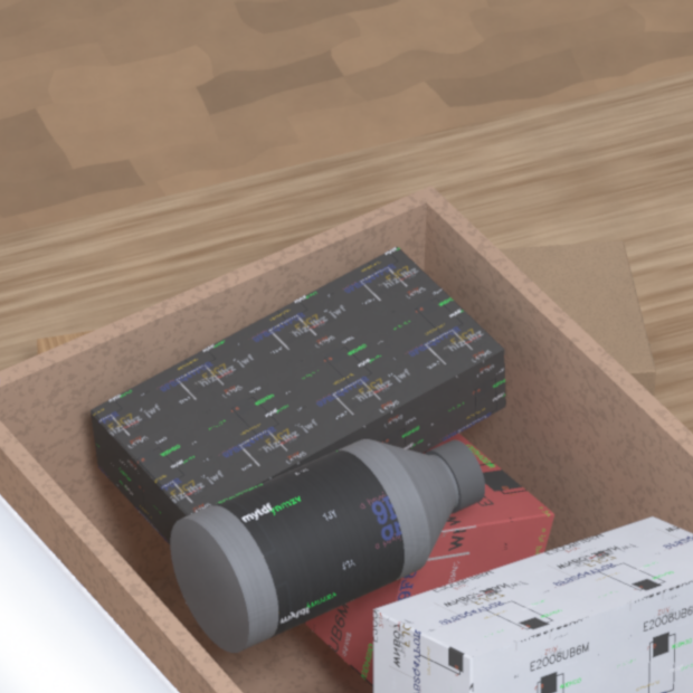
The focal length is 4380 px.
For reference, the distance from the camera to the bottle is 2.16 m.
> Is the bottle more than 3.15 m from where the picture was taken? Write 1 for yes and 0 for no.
0
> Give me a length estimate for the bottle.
0.16 m
